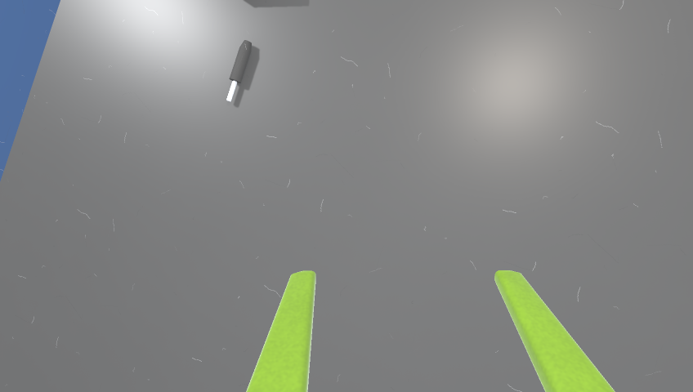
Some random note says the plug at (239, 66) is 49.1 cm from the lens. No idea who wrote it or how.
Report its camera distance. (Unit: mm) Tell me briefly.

358mm.

